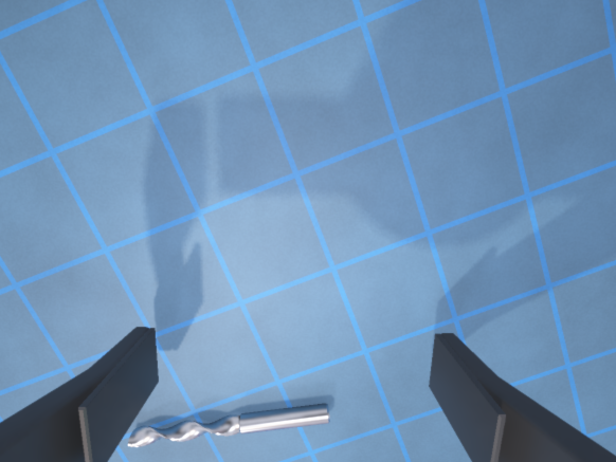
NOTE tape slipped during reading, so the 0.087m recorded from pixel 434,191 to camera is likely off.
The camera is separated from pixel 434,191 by 0.117m.
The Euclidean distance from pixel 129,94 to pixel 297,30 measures 0.059m.
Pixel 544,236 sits 0.122m from the camera.
